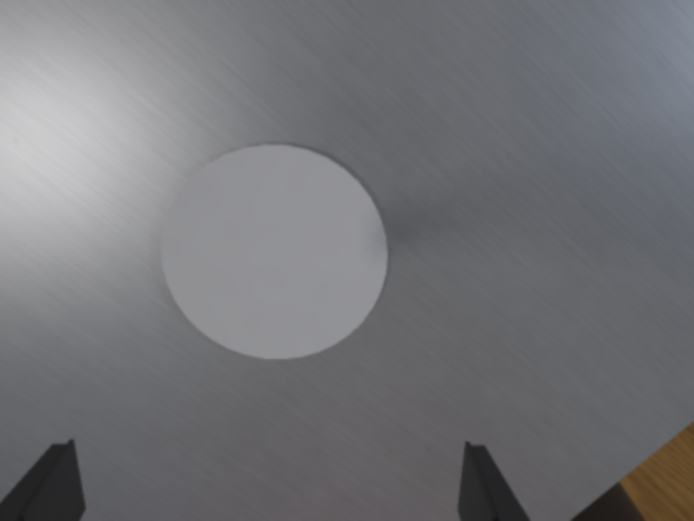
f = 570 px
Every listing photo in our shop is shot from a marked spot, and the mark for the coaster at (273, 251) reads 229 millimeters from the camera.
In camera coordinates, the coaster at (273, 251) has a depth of 229 millimeters.
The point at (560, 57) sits 212 millimeters from the camera.
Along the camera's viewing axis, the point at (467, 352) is 252 millimeters out.
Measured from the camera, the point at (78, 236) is 228 millimeters away.
